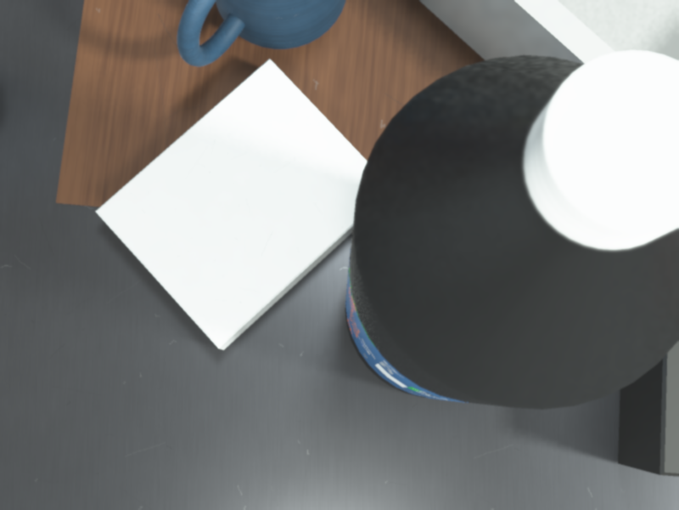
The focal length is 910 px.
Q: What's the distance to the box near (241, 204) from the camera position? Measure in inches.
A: about 17.3 inches
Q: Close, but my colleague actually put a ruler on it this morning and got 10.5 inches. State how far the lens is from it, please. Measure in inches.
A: 10.5 inches
